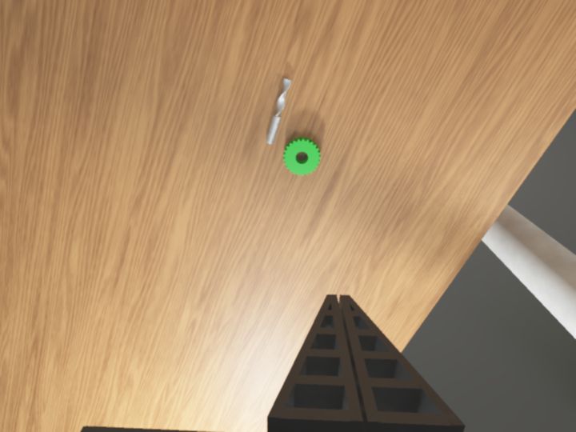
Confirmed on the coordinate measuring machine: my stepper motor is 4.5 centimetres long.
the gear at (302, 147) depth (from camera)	42.2 centimetres.
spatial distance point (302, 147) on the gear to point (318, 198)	7.4 centimetres.
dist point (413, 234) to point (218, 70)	31.2 centimetres.
